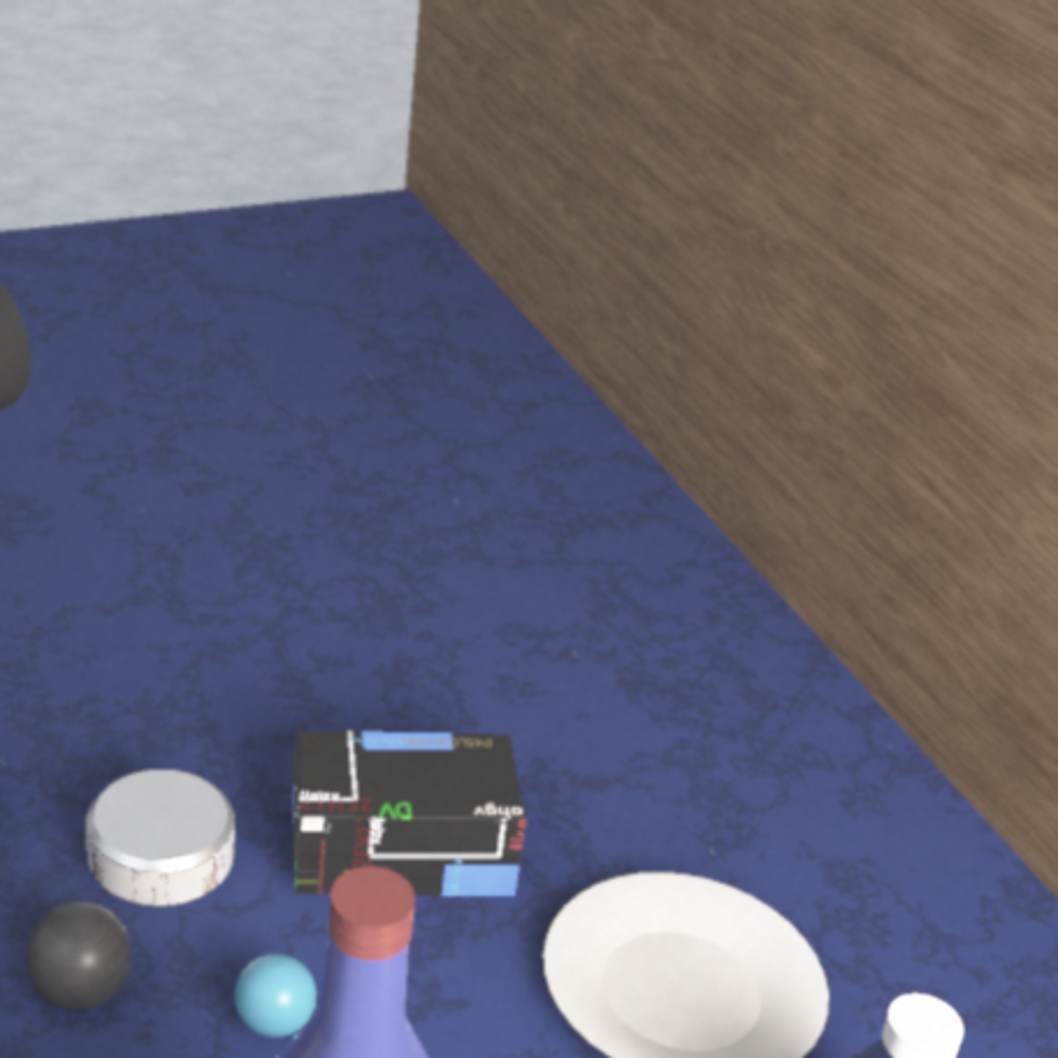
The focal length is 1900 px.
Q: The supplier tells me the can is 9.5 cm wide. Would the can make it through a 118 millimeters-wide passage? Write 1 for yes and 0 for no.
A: 1
